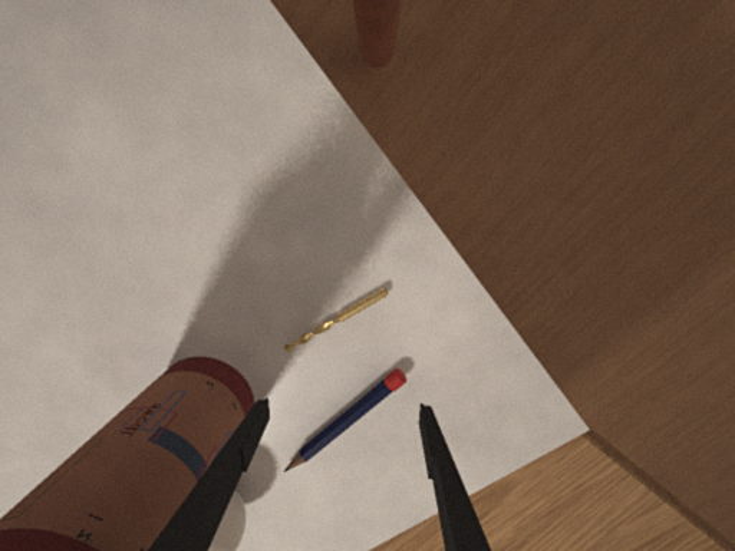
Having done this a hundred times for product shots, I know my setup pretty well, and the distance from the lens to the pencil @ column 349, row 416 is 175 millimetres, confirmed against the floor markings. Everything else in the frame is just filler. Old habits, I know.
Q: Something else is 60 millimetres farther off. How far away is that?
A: 235 millimetres.
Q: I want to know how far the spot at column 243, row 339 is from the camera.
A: 173 millimetres.
